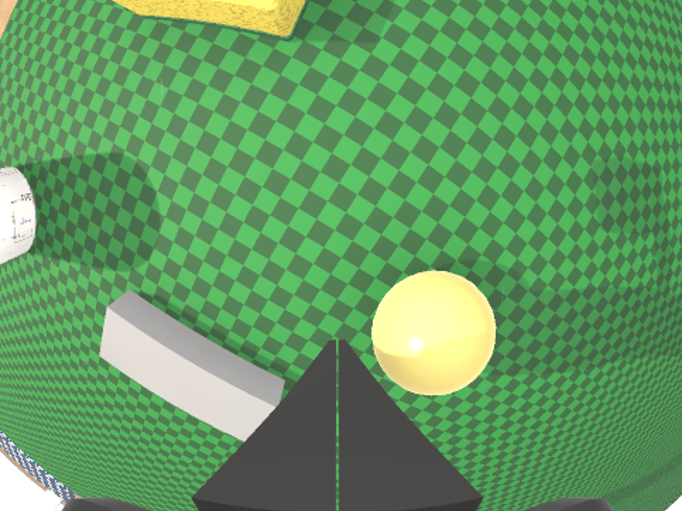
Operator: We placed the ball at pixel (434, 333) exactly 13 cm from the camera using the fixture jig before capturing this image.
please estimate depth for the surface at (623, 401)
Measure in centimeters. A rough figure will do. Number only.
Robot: 23
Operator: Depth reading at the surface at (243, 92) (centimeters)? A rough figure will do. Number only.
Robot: 15
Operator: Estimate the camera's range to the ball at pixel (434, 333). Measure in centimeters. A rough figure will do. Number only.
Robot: 13
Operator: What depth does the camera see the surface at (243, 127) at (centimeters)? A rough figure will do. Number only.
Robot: 16
